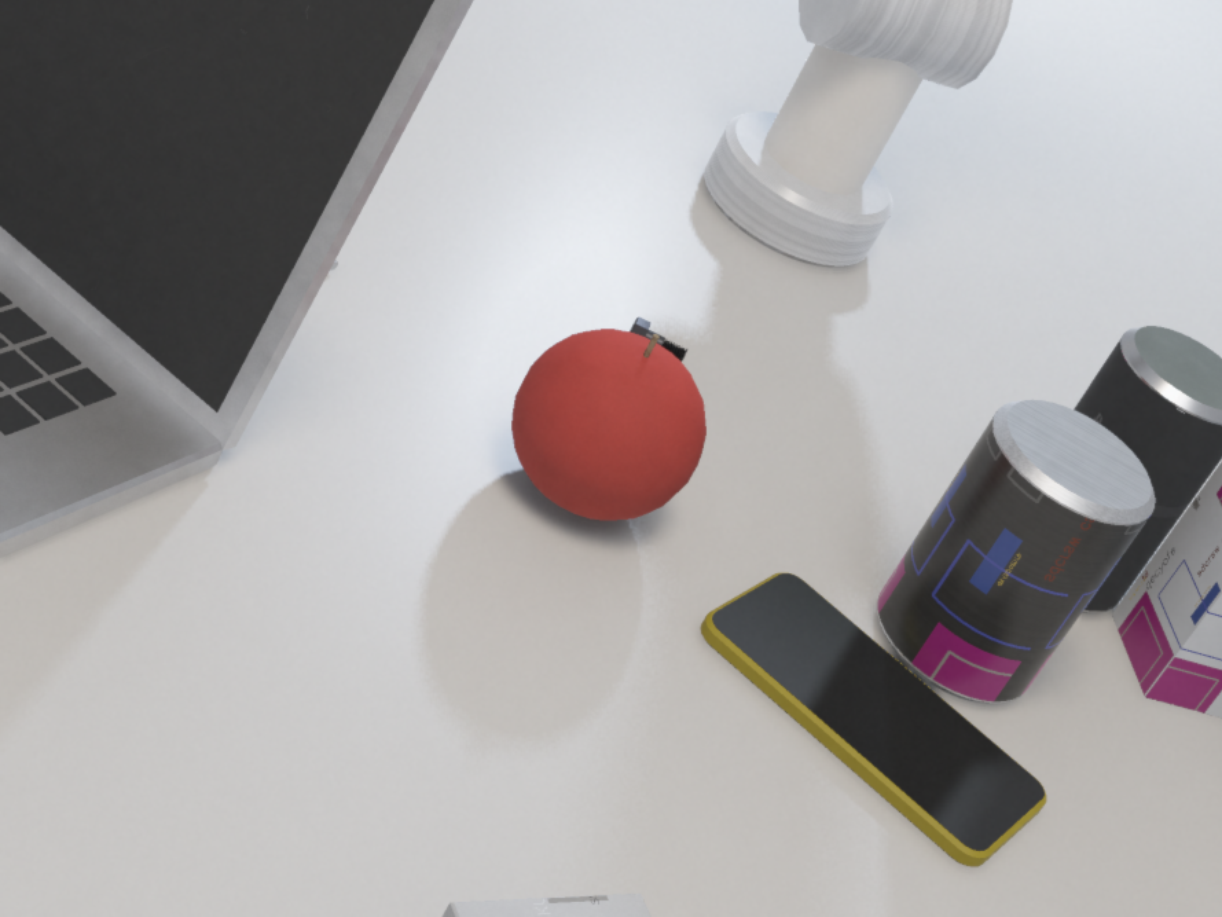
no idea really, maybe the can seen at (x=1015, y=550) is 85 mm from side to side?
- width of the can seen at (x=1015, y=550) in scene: 72 mm
